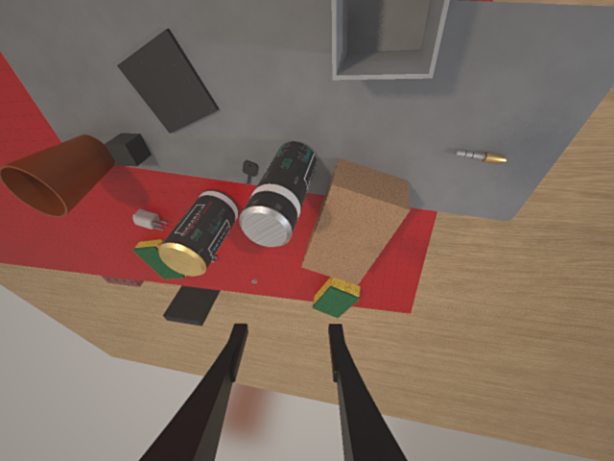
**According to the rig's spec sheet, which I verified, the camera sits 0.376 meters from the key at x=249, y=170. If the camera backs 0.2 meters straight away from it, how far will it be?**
That comes to 0.576 meters.

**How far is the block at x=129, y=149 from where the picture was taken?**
The depth is 0.361 meters.

